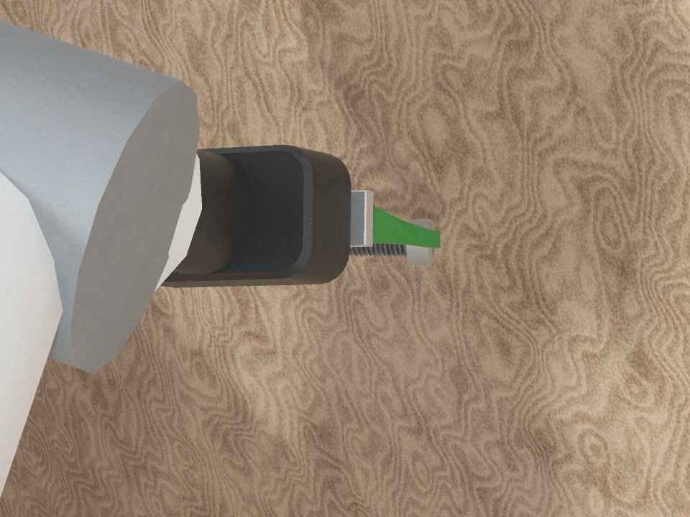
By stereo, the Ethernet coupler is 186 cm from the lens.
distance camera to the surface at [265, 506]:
145 cm.
